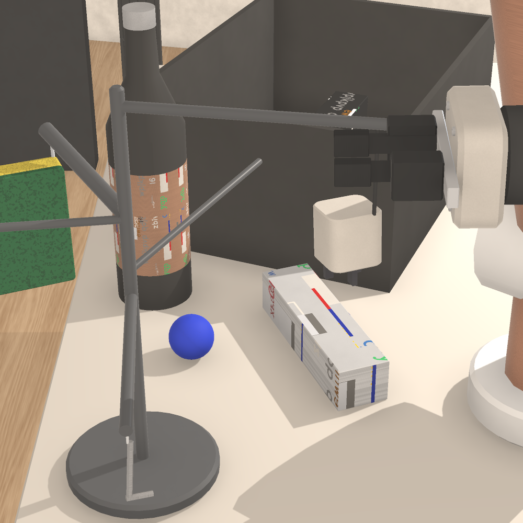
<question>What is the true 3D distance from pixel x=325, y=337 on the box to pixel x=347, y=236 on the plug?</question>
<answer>0.275 m</answer>
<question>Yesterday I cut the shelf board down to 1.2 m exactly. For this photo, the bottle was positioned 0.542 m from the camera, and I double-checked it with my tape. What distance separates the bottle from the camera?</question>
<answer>0.542 m</answer>
